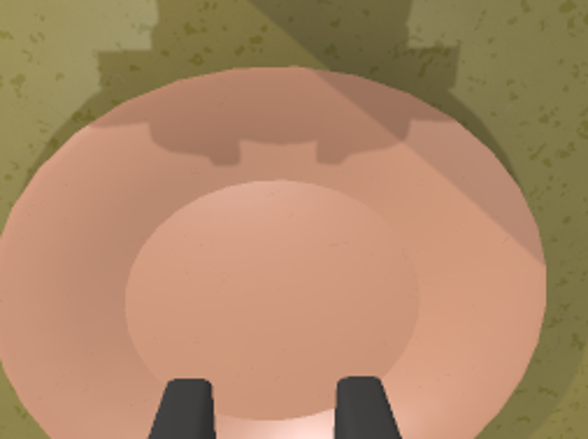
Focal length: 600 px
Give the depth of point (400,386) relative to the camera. 25.6 cm
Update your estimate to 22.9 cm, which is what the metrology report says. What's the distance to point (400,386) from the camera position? 22.9 cm
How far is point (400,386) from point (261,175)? 10.2 cm
